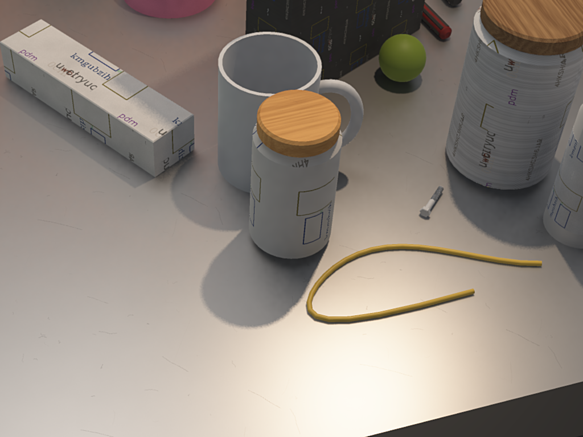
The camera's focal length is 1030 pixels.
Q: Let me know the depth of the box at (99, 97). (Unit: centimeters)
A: 84.3 cm
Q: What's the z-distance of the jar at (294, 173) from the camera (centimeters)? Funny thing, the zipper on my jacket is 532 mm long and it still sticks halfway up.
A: 71.3 cm
